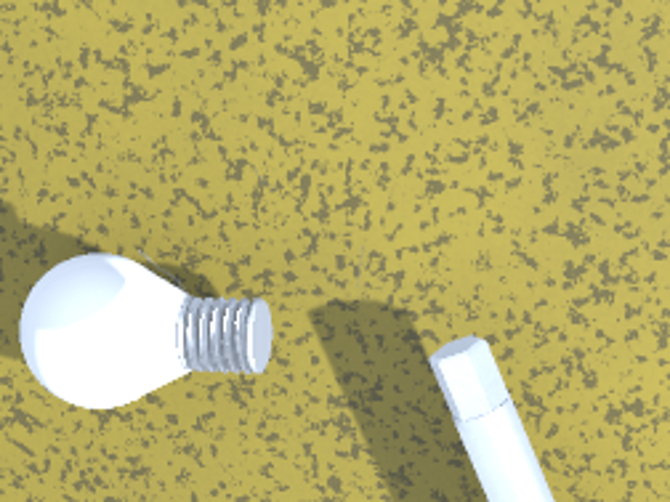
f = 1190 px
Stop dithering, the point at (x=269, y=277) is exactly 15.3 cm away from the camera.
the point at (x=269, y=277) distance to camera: 15.3 cm.
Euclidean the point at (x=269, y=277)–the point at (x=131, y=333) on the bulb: 2.1 cm.
